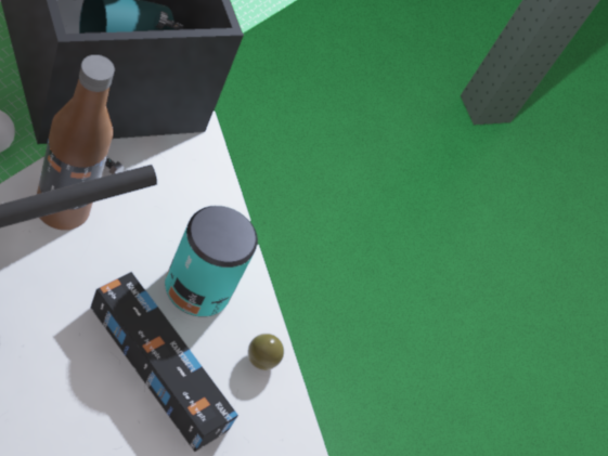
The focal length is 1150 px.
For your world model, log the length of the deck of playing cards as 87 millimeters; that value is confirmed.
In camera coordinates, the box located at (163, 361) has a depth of 1125 millimeters.
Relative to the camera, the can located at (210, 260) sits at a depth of 1124 millimeters.
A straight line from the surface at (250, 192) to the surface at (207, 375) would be 1283 millimeters long.
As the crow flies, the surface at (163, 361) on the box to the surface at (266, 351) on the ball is 110 millimeters.
